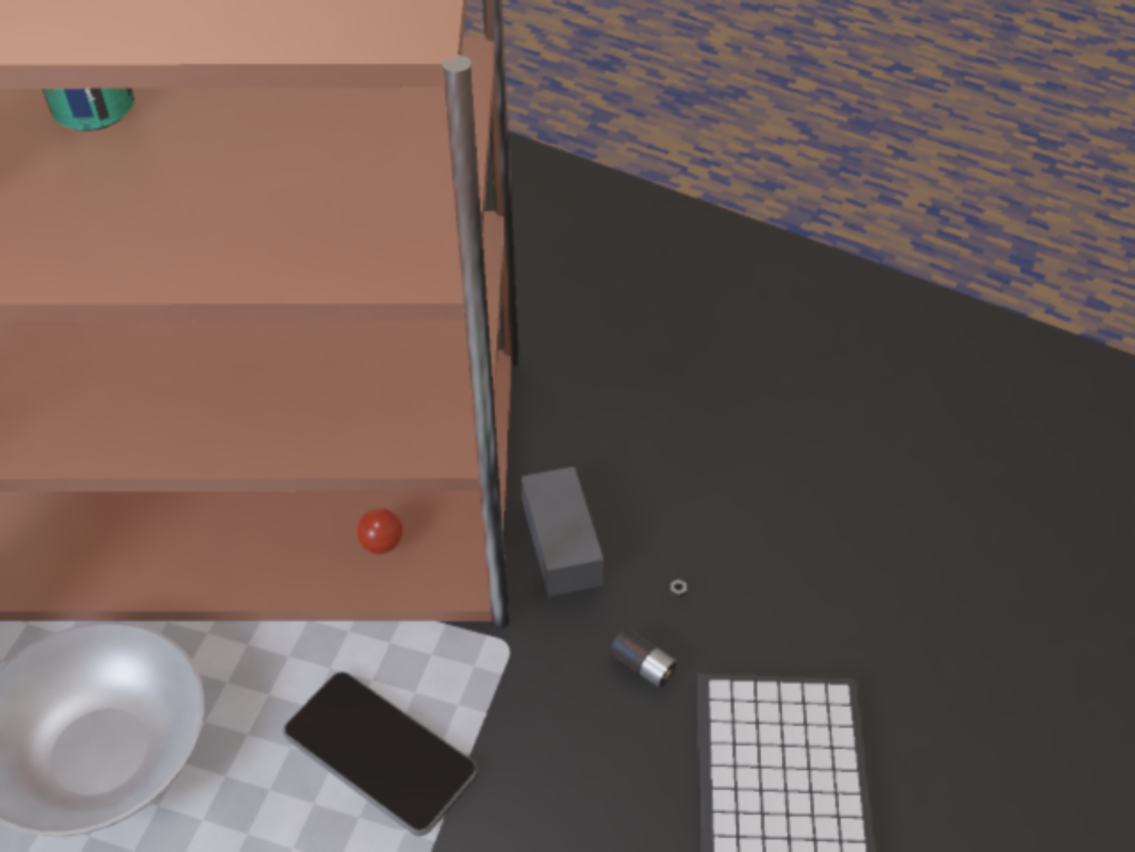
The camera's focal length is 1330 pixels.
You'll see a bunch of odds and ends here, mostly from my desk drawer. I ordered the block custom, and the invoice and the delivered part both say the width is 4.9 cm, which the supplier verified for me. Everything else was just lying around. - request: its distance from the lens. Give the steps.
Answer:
Physical size ≈ 4.9 cm (from the question)
Edge pixels: (532, 538), (590, 522)
Size in pixels = √((590 - 532)² + (538 - 522)²) = 60 px
Depth = focal length · physical size / size in pixels = 1330 · 4.9 / 60 = 108.6 cm
